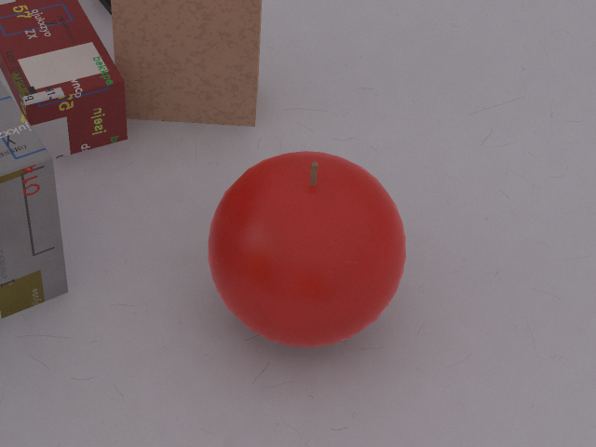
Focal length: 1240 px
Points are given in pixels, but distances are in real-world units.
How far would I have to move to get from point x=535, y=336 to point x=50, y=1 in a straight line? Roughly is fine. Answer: 28 centimetres
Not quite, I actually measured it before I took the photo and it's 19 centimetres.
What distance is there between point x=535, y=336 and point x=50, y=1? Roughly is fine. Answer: 19 centimetres
